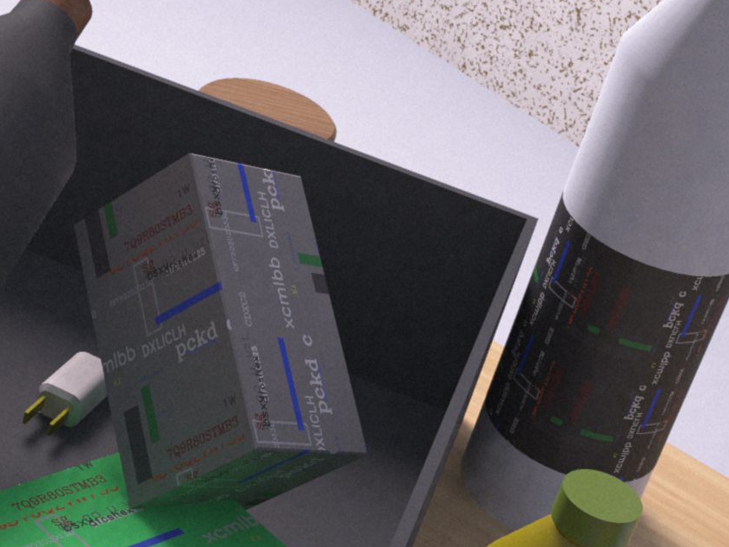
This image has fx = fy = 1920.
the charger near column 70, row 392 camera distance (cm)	87
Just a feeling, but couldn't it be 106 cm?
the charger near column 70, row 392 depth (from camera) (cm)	87
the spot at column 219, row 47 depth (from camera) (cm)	353
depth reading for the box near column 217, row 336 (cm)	74
